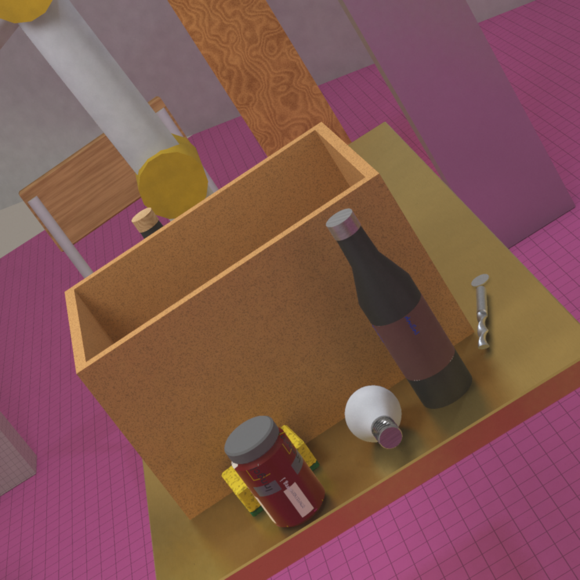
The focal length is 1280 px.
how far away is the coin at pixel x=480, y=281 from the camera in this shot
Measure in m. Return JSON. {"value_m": 1.5}
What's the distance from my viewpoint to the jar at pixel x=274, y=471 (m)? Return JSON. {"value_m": 1.27}
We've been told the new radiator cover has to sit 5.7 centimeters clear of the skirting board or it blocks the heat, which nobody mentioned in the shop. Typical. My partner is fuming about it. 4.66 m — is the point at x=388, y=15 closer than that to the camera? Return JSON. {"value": true}
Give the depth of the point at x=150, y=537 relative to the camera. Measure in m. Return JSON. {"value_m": 3.2}
